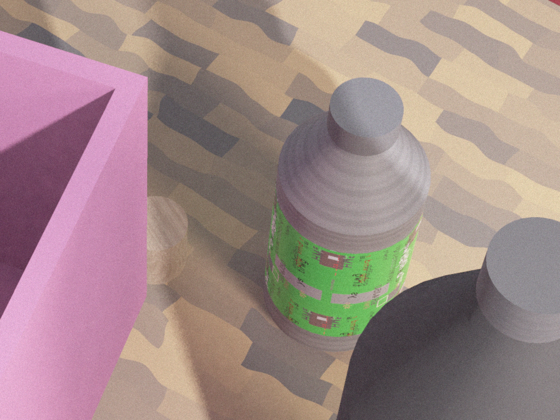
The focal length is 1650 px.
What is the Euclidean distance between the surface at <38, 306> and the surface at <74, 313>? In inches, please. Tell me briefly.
The distance is about 2.3 inches.
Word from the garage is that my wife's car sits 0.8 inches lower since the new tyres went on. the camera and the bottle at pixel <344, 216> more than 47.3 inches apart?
no
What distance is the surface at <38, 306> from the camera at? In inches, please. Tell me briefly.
Maybe 22.9 inches.
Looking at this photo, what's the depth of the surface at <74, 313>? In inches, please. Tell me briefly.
I'd estimate 25.2 inches.
